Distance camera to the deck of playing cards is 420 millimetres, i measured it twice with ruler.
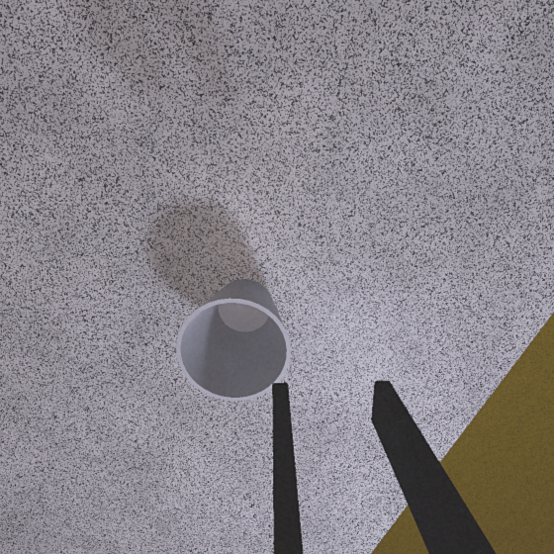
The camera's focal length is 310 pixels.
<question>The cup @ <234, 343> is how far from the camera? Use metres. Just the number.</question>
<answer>0.28</answer>
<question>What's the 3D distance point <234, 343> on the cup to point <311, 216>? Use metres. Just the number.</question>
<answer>0.134</answer>
